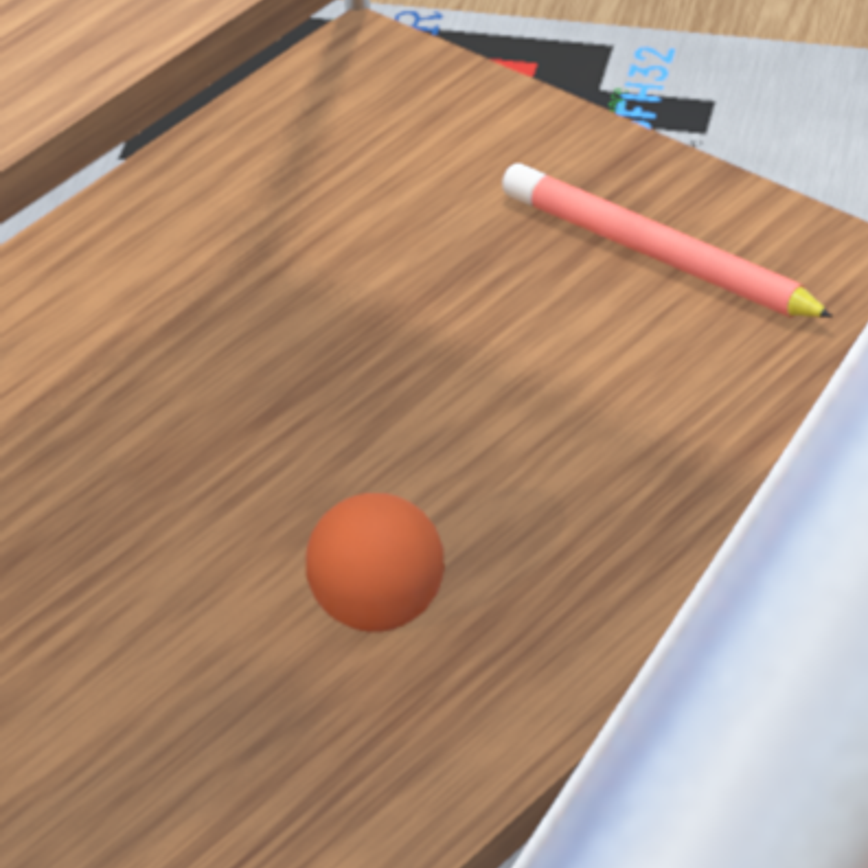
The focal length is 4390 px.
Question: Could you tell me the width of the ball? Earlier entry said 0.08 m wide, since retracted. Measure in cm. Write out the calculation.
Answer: Depth: about 124.5 cm
Endpoints: (326, 610), (423, 513)
Span in pixels = sqrt((423 - 326)^2 + (610 - 513)^2) = 137 px
Actual span = depth * span in pixels / focal length = 124.5 * 137 / 4390 = 3.9 cm
